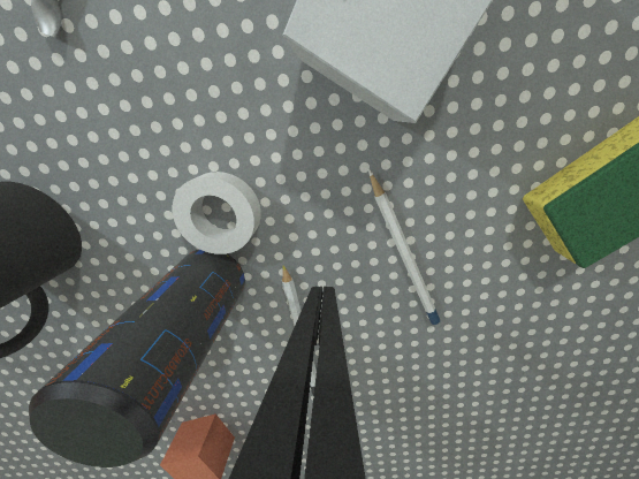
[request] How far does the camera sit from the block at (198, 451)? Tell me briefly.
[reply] The block at (198, 451) sits 28.5 centimeters from the camera.
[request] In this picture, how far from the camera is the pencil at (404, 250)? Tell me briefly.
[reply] Measured from the camera, the pencil at (404, 250) is 21.9 centimeters away.
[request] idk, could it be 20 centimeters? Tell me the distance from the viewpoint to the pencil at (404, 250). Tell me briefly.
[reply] The pencil at (404, 250) has a depth from the camera of 21.9 centimeters.
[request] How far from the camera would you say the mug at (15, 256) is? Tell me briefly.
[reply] The distance between the lens and the mug at (15, 256) is 19.8 centimeters.
